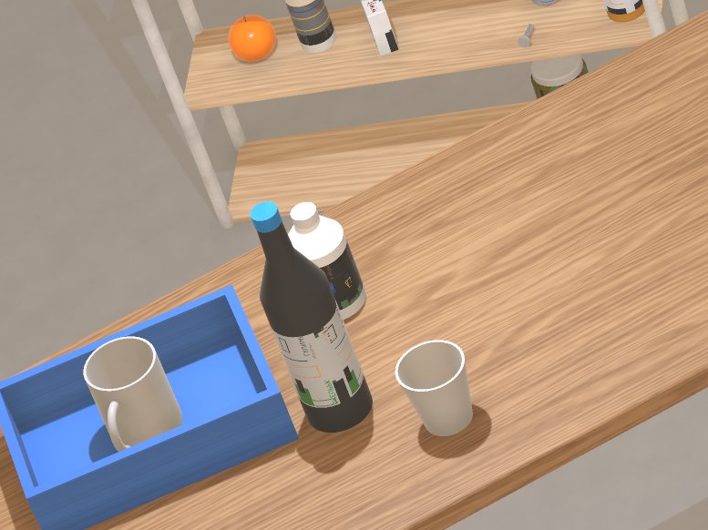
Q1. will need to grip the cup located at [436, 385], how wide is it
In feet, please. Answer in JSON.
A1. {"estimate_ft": 0.2}

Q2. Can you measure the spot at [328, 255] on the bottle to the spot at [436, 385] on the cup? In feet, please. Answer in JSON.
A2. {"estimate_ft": 0.7}

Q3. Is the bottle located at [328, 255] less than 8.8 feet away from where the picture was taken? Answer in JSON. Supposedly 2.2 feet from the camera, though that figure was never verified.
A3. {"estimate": false}

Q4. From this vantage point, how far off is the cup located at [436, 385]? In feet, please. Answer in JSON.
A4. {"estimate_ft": 13.4}

